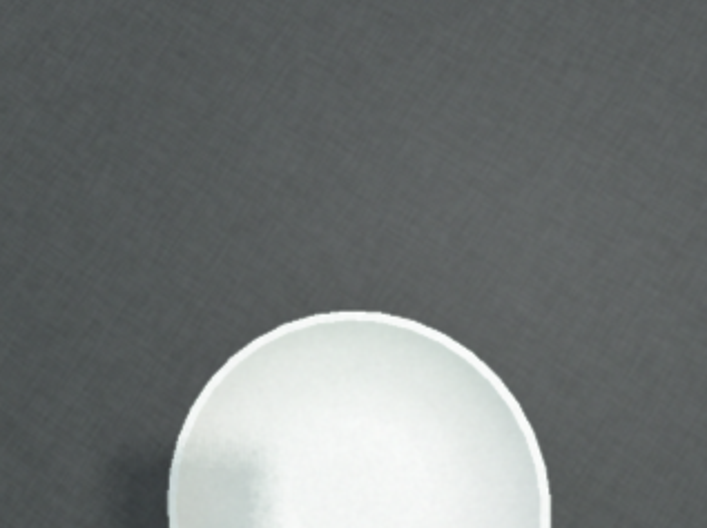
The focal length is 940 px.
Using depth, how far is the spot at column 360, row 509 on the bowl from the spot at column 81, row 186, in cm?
My estimate is 17.9 cm.

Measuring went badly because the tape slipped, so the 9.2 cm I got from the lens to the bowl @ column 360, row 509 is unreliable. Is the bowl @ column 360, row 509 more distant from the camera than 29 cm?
Yes

